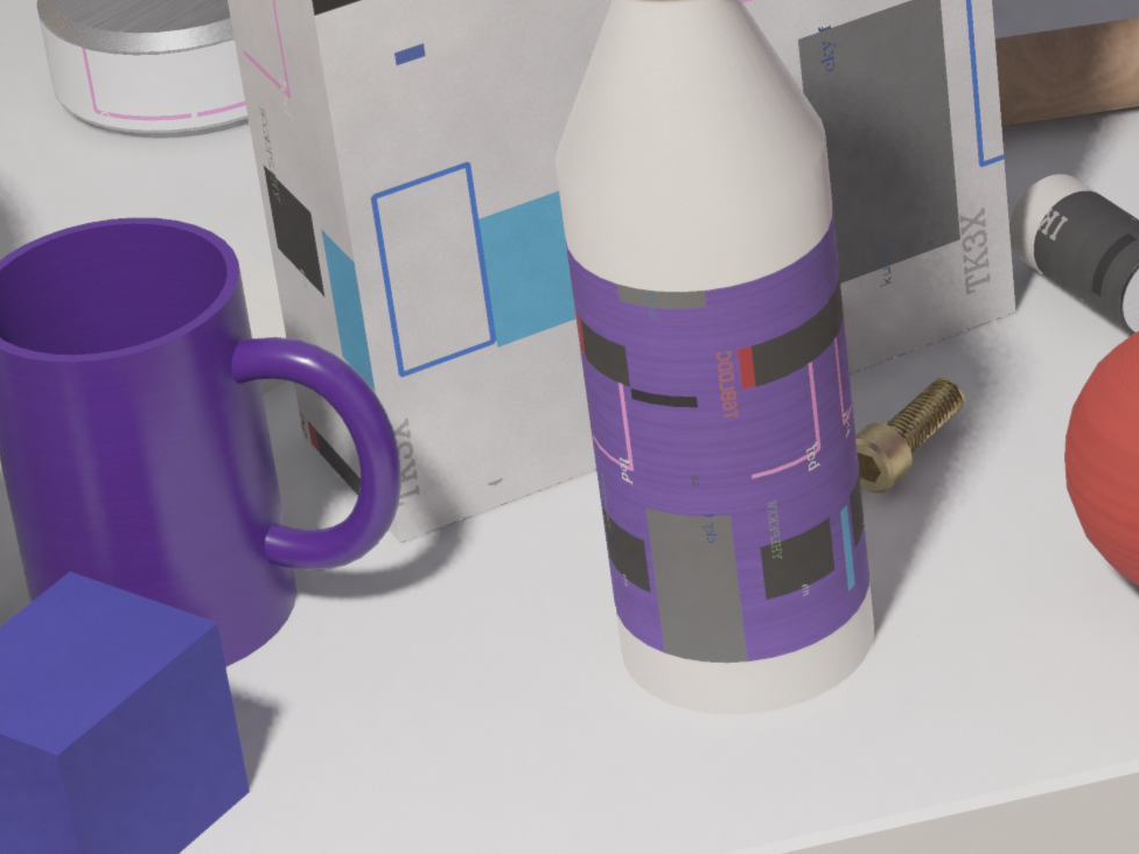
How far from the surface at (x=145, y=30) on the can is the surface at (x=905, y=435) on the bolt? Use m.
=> 0.296
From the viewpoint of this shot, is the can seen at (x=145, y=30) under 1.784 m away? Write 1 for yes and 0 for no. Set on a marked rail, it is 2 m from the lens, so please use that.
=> 0
